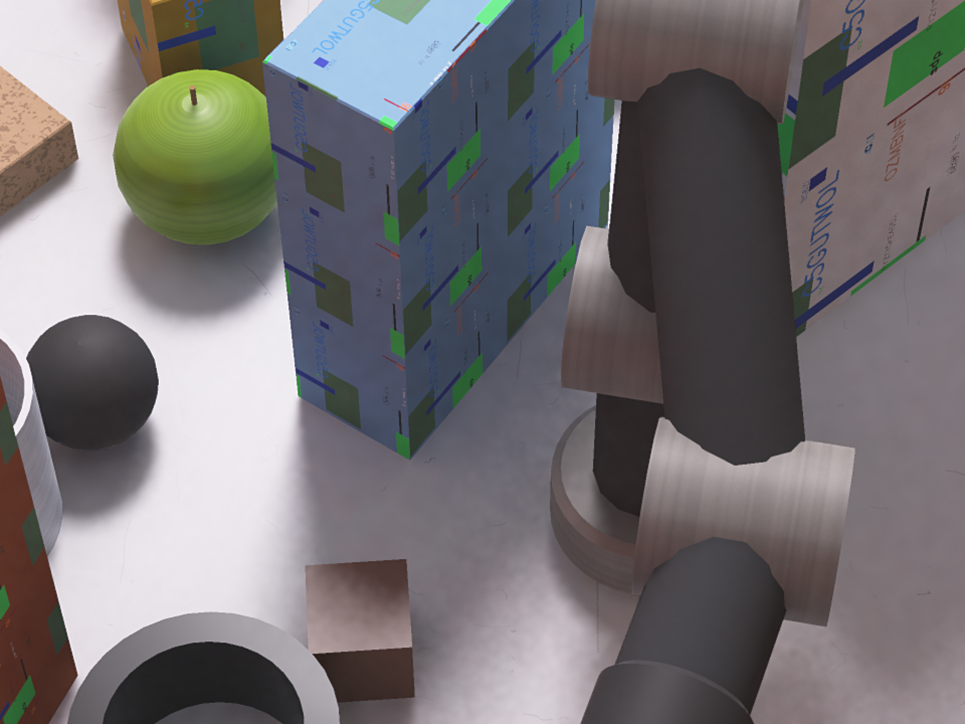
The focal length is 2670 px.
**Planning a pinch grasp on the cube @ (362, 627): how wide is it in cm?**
4 cm

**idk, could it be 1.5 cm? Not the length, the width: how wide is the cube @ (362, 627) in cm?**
4 cm

